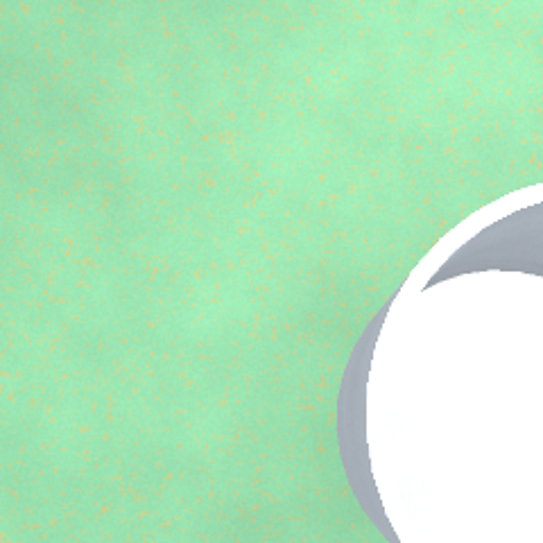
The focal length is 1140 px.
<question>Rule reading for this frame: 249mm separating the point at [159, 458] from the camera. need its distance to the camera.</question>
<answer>249mm.</answer>
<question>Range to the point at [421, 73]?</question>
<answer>Roughly 261mm.</answer>
